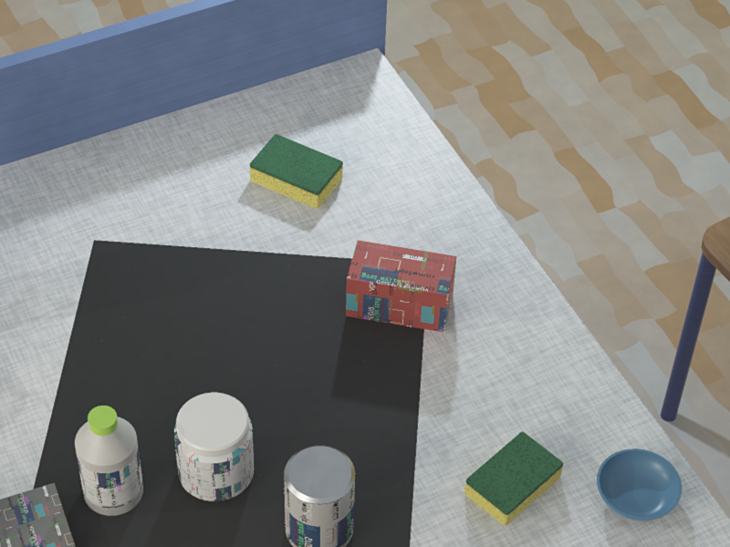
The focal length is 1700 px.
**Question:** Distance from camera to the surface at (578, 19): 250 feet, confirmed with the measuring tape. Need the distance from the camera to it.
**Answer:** I think there's been a mix-up: it looks like 12.1 feet, not 250 feet.

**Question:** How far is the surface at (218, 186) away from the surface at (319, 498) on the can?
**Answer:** approx. 1.9 feet

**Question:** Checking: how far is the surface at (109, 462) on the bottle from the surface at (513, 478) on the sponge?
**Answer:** approx. 1.4 feet

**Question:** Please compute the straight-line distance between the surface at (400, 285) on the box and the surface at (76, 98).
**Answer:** approx. 1.7 feet

